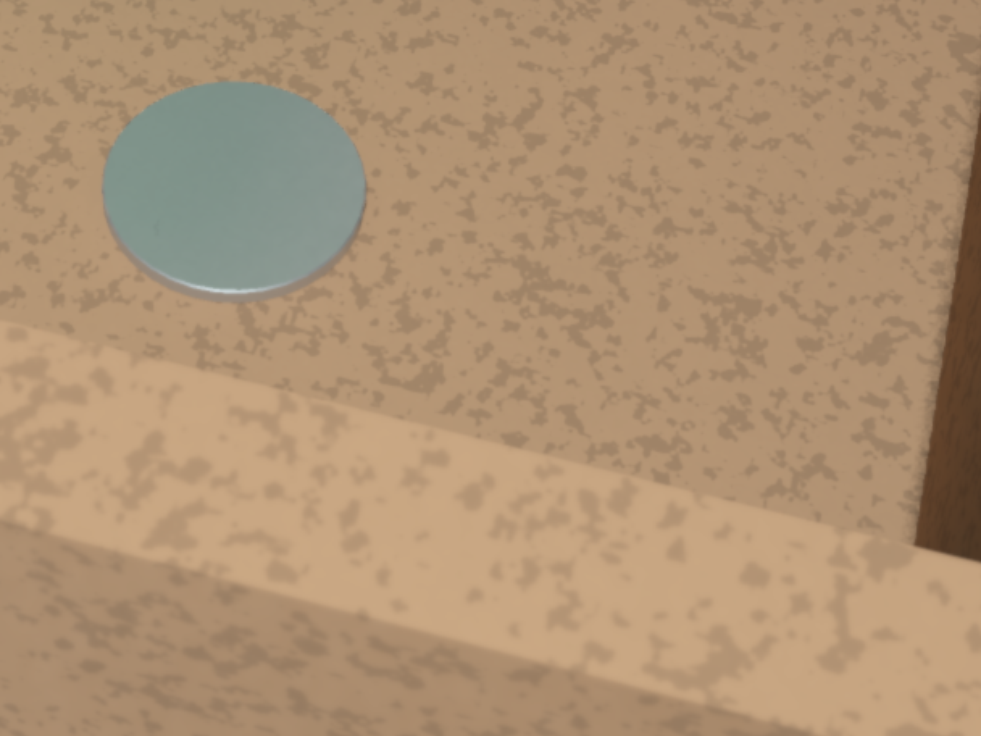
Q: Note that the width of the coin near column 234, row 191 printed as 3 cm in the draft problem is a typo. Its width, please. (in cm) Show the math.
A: Depth: about 22.9 cm
Edges: (102, 192), (365, 192)
Size in pixels = 365 - 102 = 263 px
Focal length: about 2420 px
Physical size = depth * size in pixels / focal length = 22.9 * 263 / 2420 = 2.5 cm
